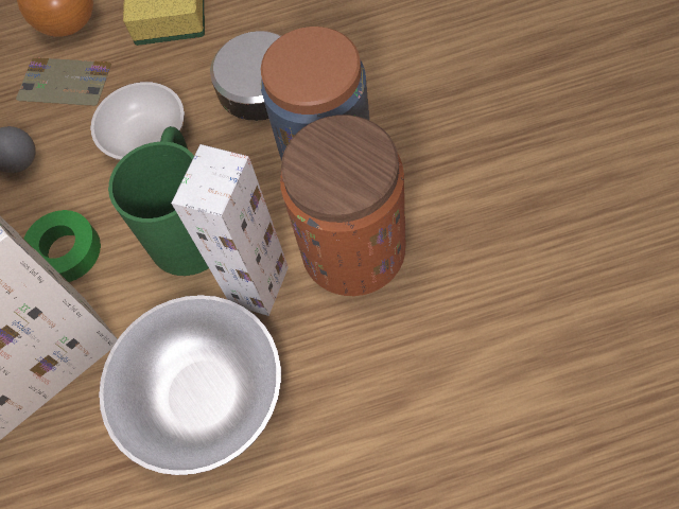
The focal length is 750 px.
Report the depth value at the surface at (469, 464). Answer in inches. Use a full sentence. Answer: The distance from the camera to the surface at (469, 464) is 21.8 inches.
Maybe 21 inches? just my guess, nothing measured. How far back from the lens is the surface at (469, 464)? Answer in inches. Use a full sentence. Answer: Relative to the camera, the surface at (469, 464) sits at a depth of 21.8 inches.
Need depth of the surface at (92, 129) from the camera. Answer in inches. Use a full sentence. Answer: The distance from the camera to the surface at (92, 129) is 27 inches.
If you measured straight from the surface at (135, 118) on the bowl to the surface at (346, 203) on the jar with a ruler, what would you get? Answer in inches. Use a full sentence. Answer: As the crow flies, the surface at (135, 118) on the bowl to the surface at (346, 203) on the jar is 12.2 inches.
